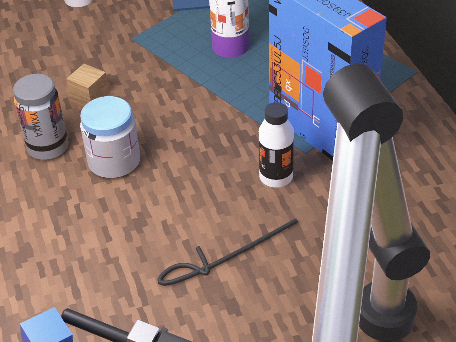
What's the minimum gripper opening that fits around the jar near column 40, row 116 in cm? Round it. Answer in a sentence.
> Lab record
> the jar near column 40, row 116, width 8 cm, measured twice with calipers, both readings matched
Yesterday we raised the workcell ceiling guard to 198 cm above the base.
The span of the jar near column 40, row 116 from edge to edge is 8 cm.
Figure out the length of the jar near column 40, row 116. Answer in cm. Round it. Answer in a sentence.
The true length of the jar near column 40, row 116, not its pixel size, is 17 cm.
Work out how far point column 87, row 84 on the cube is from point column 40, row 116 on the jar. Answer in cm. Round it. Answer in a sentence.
The vector from point column 87, row 84 on the cube to point column 40, row 116 on the jar has a length of 18 cm.
